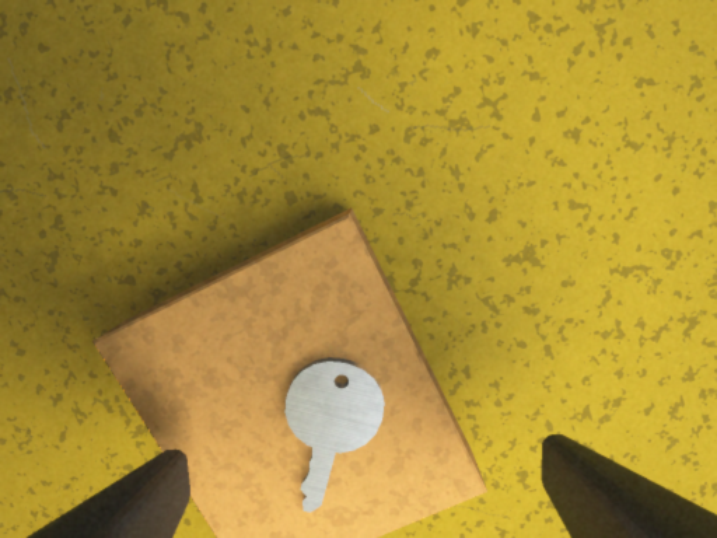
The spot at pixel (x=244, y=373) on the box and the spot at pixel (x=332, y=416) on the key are 2.7 cm apart.
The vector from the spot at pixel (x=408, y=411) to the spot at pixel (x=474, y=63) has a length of 10 cm.
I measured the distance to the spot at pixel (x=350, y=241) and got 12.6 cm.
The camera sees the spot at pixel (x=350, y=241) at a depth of 12.6 cm.
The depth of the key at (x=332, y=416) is 13.3 cm.
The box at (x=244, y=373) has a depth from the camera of 13.4 cm.
